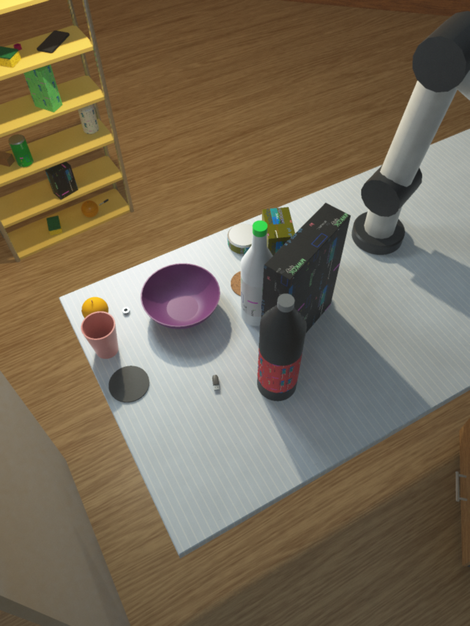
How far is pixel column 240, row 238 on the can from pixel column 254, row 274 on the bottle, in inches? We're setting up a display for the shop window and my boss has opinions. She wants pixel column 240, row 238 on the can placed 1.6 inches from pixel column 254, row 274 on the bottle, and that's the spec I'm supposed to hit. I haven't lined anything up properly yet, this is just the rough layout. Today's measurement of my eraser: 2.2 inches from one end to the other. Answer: 11.5
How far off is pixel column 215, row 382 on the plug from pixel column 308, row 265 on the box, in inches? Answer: 13.8
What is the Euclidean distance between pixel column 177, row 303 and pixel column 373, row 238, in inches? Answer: 20.9
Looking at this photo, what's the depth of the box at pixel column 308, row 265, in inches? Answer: 41.1
